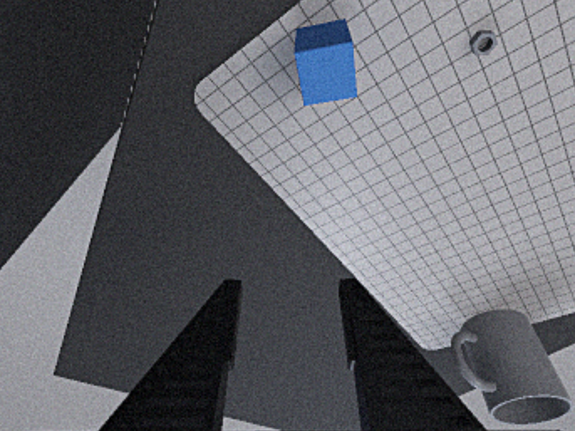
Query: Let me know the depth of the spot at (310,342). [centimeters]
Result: 47.1 centimeters
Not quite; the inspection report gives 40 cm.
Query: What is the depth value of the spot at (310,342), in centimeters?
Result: 40 centimeters
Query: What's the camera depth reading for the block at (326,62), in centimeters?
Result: 15.4 centimeters
